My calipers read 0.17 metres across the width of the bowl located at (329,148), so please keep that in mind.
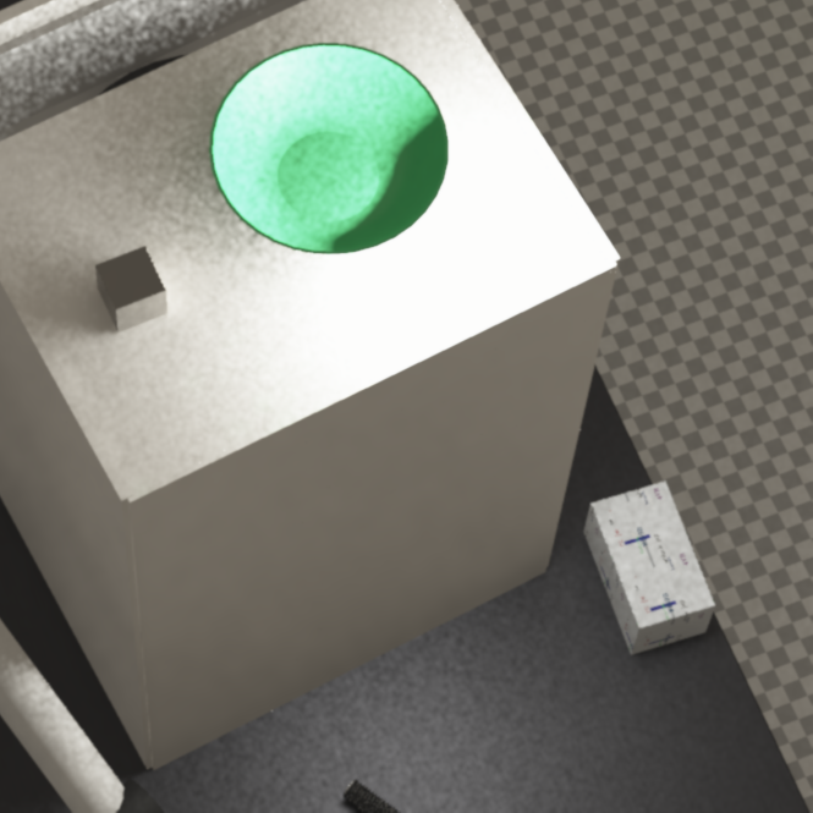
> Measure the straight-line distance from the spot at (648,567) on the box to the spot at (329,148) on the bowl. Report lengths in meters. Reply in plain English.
The segment joining the spot at (648,567) on the box and the spot at (329,148) on the bowl has a length of 0.63 metres.
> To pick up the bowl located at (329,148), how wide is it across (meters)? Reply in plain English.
Edge to edge, the bowl located at (329,148) spans 0.17 metres.
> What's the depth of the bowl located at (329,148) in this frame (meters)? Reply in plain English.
Along the camera's viewing axis, the bowl located at (329,148) is 2.38 metres out.
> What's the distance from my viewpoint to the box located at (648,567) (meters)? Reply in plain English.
The z-distance from the camera to the box located at (648,567) is 2.83 metres.
